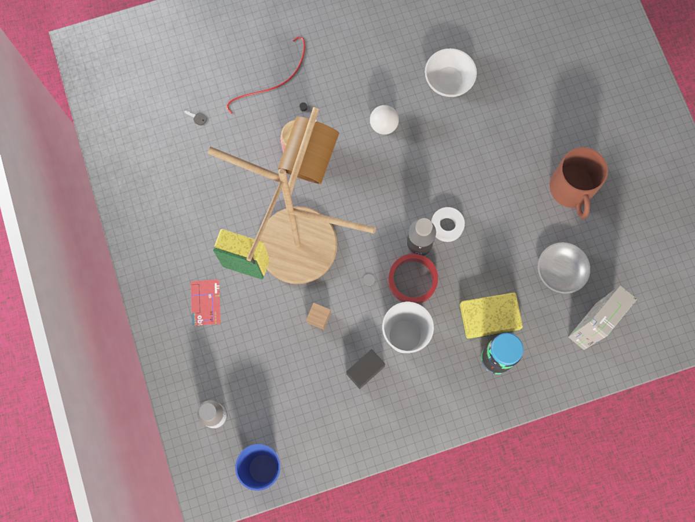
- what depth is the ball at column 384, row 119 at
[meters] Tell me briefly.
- Approximately 1.8 metres.
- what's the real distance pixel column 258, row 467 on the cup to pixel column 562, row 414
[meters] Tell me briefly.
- Estimated: 1 metre.
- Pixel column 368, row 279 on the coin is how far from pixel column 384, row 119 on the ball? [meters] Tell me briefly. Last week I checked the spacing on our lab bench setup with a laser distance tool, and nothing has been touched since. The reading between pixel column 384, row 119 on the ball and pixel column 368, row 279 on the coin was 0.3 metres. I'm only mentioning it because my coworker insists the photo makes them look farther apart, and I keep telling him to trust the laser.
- 0.3 metres
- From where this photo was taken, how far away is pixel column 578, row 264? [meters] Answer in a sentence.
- The depth is 1.7 metres.
